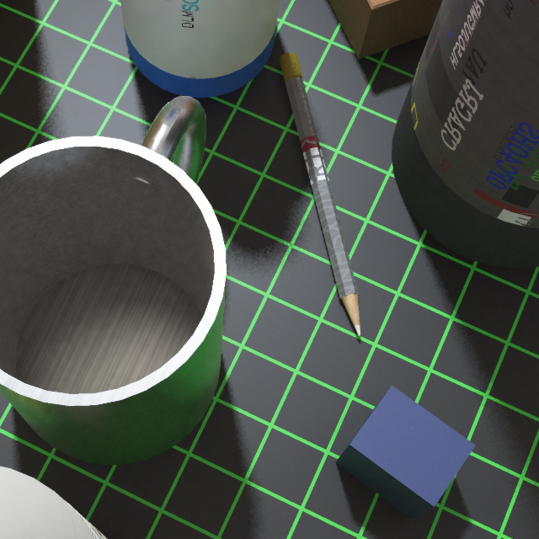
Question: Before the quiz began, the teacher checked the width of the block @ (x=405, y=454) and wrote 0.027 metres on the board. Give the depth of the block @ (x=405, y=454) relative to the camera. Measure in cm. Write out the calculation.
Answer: Real size ~ 2.7 cm (as stated)
Edges: (363, 424), (448, 485)
Size in pixels = sqrt((448 - 363)**2 + (485 - 424)**2) = 105 px
Focal length ~ 1040 px
Depth = focal length * real size / size in pixels = 1040 * 2.7 / 105 = 26.7 cm
